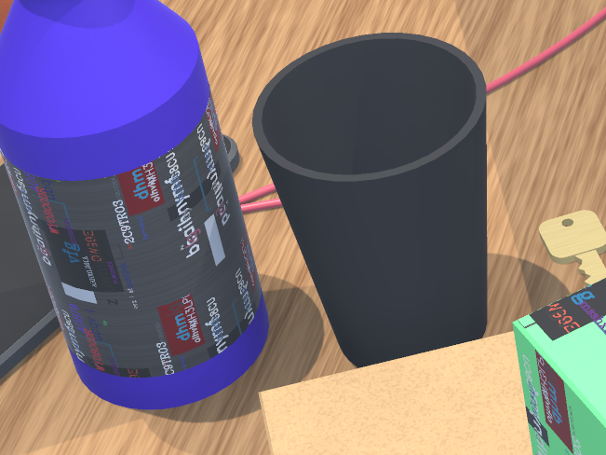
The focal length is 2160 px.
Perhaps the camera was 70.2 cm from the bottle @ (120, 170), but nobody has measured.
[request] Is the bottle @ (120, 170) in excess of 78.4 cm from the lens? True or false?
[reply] False.
